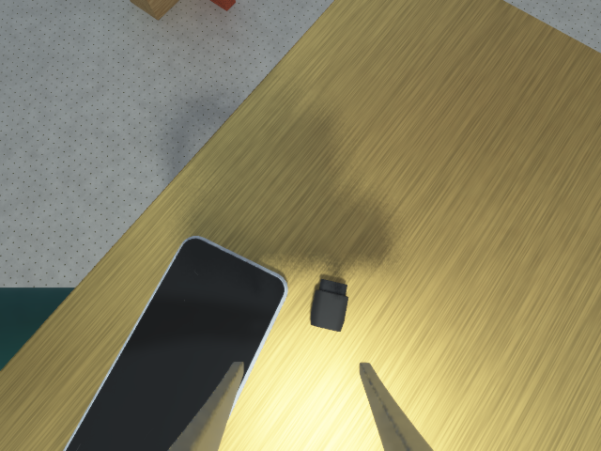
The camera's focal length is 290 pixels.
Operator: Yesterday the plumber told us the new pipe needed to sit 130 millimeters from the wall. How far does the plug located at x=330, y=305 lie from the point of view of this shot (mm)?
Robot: about 173 millimeters
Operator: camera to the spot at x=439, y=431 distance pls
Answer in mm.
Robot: about 168 millimeters
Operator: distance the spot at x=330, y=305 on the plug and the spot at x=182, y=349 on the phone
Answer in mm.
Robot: about 92 millimeters
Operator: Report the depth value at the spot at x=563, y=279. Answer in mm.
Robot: about 186 millimeters
